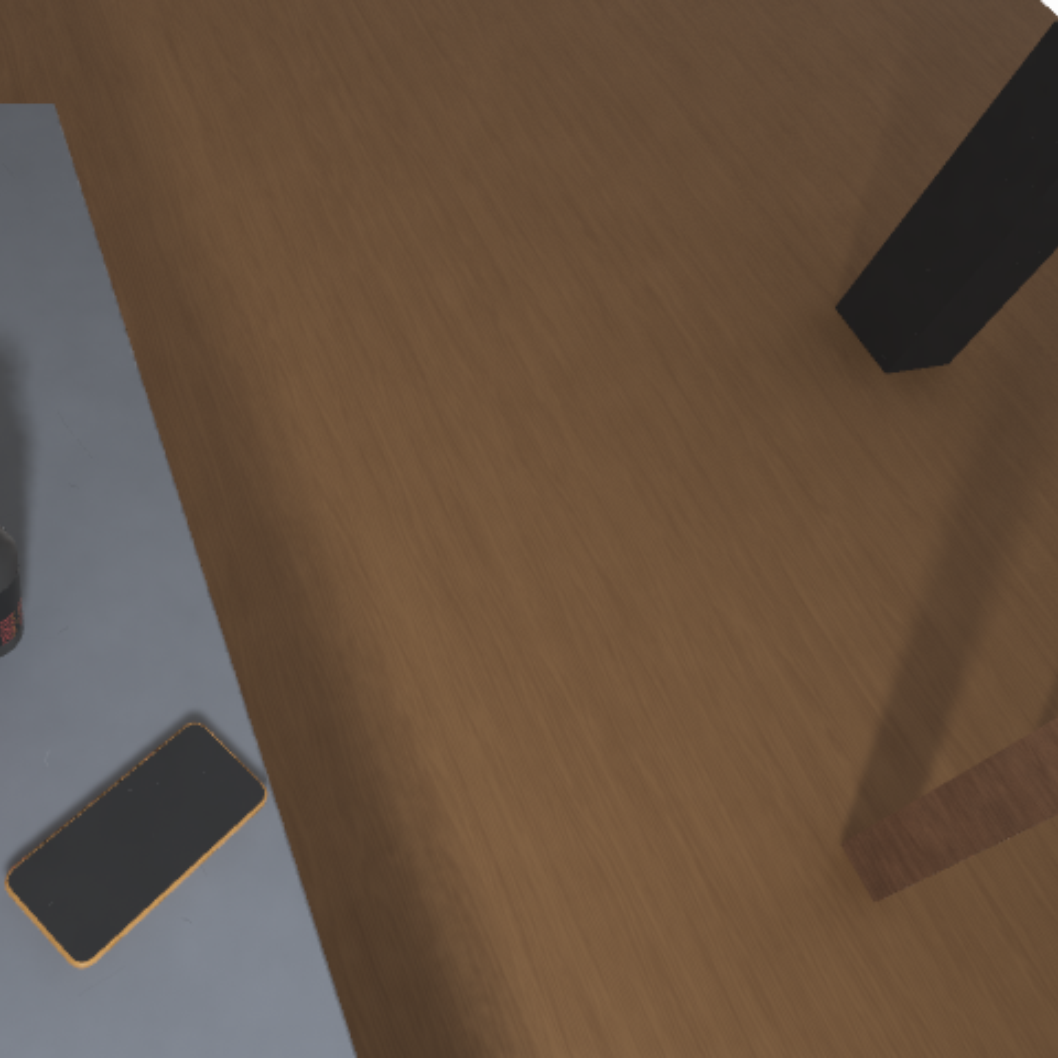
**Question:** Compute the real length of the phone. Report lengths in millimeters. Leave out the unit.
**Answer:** 151

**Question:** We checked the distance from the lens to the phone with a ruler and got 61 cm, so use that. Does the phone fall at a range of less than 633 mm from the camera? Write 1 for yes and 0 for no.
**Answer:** 1

